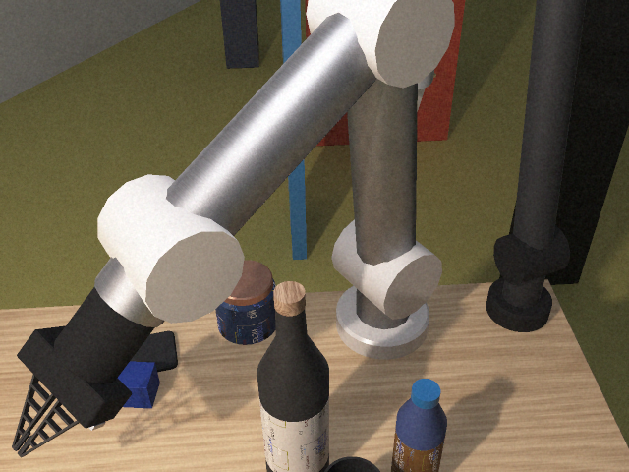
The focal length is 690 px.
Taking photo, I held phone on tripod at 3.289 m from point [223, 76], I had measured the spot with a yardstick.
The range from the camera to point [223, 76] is 3.289 m.
